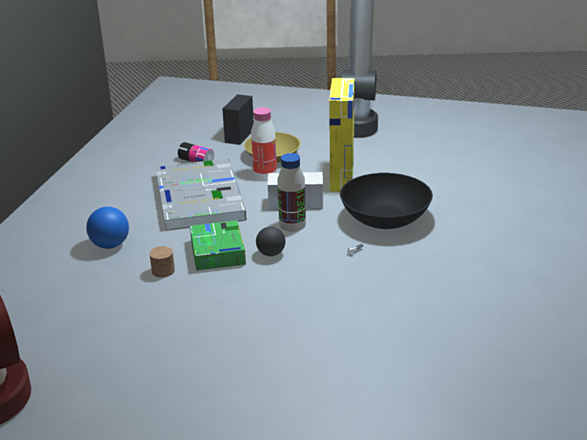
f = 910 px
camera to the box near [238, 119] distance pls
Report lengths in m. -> 1.73
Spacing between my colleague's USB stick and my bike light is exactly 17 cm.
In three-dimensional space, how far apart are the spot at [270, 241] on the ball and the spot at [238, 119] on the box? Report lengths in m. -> 0.42
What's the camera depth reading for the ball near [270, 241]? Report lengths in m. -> 1.39
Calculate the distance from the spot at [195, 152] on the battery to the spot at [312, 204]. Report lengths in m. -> 0.27
